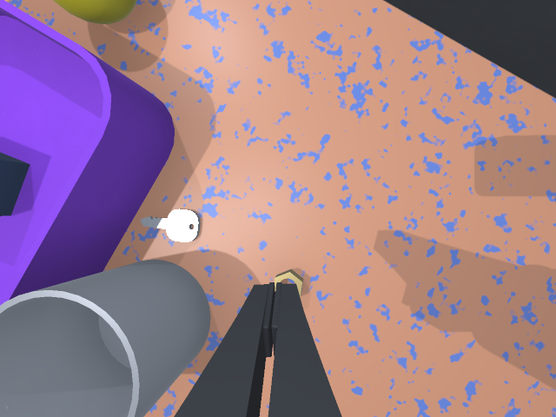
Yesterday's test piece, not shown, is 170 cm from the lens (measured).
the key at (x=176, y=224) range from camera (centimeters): 22
